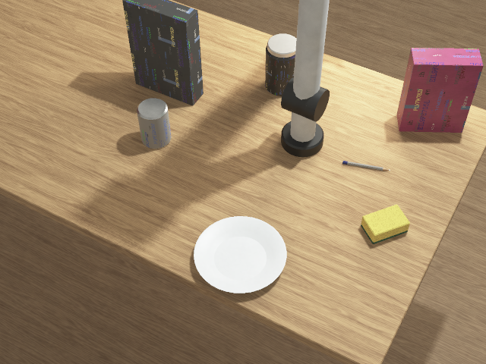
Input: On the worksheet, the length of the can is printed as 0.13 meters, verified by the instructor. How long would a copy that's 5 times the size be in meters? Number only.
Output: 0.65
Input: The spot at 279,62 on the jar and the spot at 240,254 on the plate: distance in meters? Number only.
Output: 0.56
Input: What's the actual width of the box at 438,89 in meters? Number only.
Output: 0.18
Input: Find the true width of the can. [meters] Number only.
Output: 0.08
